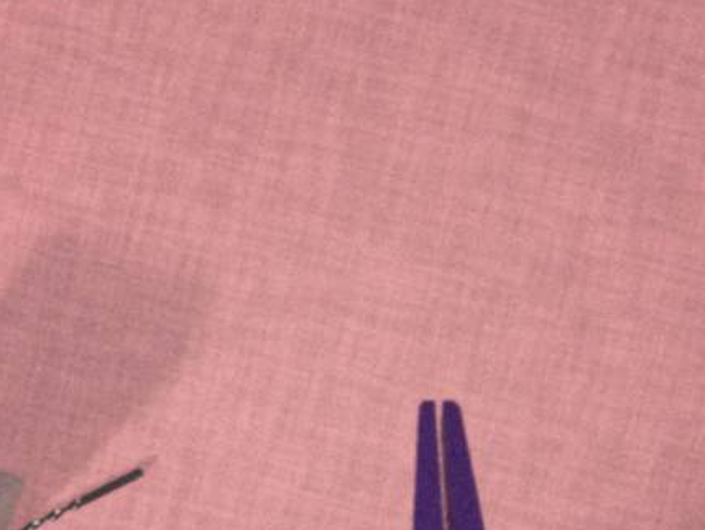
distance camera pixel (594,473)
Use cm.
About 30.1 centimetres.

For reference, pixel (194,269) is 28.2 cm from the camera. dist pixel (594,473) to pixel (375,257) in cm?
I get 9.6 centimetres.

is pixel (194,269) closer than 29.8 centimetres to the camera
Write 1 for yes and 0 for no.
1

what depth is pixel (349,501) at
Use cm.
28.2 centimetres.

